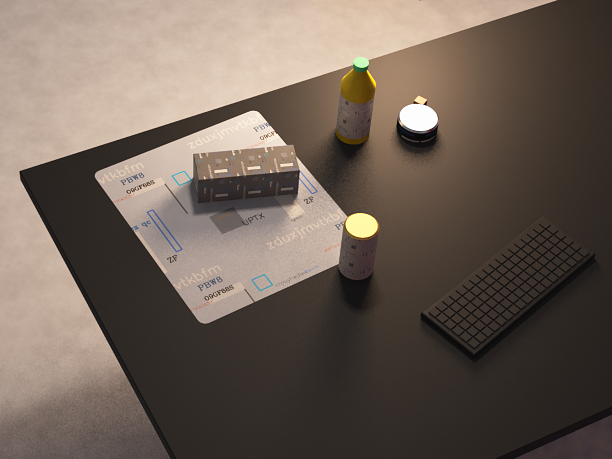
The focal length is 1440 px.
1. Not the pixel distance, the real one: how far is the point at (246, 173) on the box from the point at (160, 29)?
5 ft
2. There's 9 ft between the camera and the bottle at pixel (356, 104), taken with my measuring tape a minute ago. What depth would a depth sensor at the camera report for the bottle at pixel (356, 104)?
9 ft
